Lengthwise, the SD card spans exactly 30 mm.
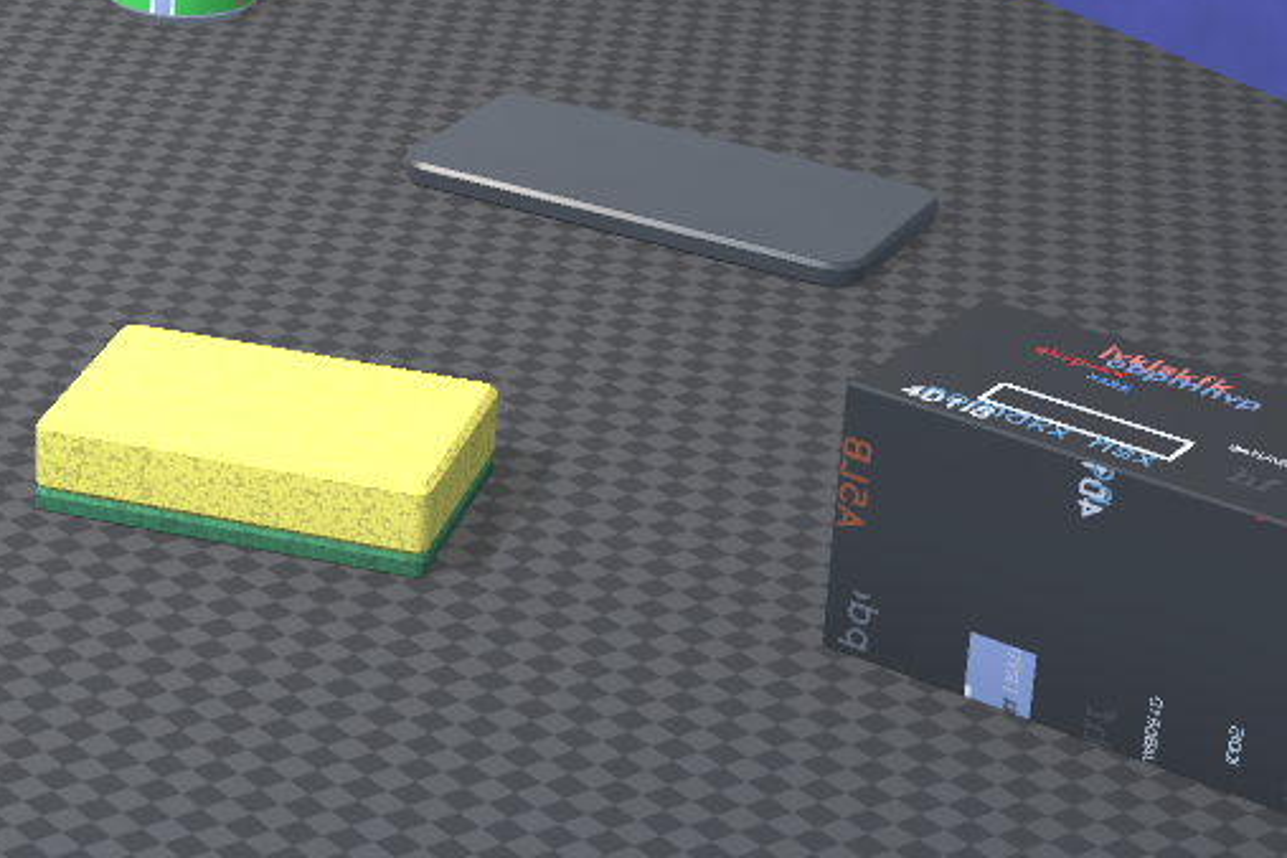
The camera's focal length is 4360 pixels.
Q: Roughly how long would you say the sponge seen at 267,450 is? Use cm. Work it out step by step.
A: Depth ≈ 113.6 cm
Edges: (48, 413), (484, 486)
Span in pixels = √((484 − 48)² + (486 − 413)²) = 442 px
Real span = depth × span in pixels ÷ focal length = 113.6 × 442 ÷ 4360 = 11.5 cm
